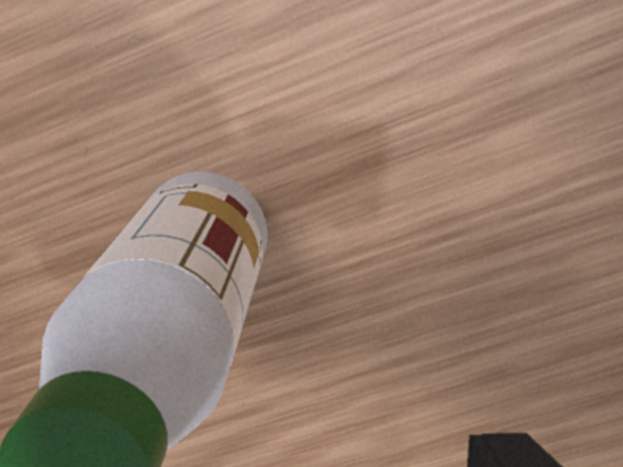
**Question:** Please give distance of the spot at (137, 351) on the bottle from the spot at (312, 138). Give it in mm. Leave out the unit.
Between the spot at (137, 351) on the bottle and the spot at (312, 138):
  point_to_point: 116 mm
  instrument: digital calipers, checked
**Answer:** 116

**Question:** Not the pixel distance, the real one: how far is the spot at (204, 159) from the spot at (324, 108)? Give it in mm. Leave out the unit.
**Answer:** 45

